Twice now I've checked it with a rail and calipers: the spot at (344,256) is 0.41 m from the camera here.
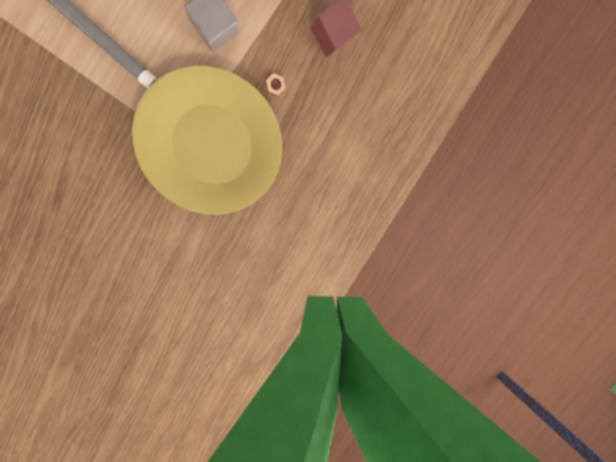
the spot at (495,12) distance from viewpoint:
0.353 m
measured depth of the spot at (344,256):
0.41 m
